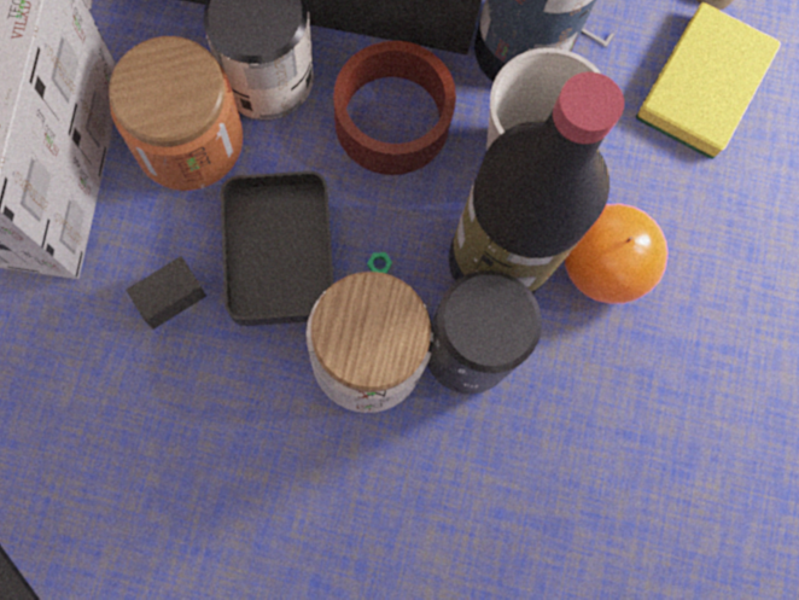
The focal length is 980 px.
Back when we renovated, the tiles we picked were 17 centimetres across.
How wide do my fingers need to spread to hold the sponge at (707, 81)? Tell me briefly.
roughly 7 centimetres

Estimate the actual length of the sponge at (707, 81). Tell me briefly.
About 10.9 centimetres.

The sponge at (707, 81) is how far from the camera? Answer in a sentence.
The sponge at (707, 81) sits about 76.3 centimetres away.

